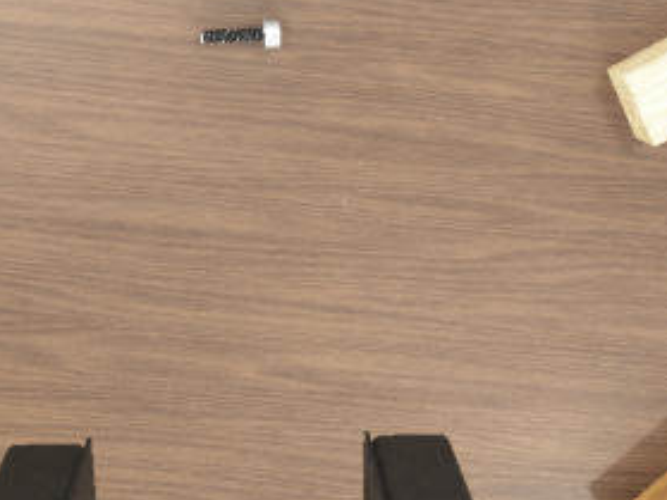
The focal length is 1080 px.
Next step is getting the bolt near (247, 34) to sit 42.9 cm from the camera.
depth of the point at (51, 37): 38.7 cm
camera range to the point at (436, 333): 44 cm
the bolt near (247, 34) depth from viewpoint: 38.8 cm
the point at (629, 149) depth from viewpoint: 42.7 cm
